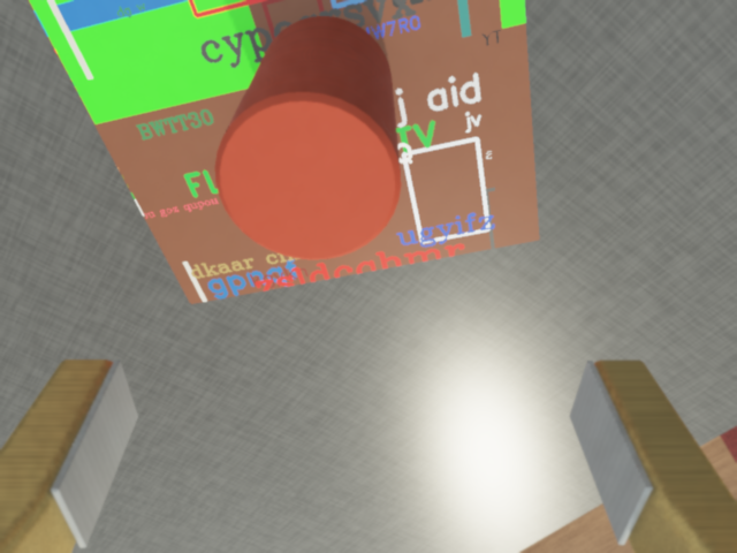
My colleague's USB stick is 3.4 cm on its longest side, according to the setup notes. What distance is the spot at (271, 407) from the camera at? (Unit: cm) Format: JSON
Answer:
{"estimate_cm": 30.5}
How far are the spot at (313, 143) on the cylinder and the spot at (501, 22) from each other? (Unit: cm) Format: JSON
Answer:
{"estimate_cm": 8.5}
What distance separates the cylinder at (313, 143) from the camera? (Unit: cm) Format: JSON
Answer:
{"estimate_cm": 12.2}
